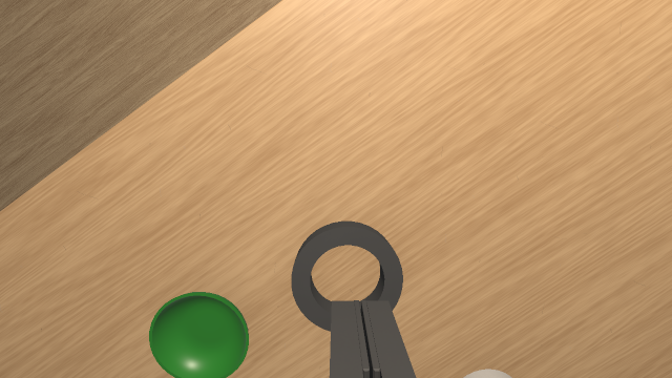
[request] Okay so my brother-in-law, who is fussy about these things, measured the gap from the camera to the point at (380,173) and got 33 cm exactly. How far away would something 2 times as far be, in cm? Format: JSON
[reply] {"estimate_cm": 66}
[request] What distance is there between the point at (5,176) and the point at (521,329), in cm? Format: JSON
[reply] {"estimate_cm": 184.7}
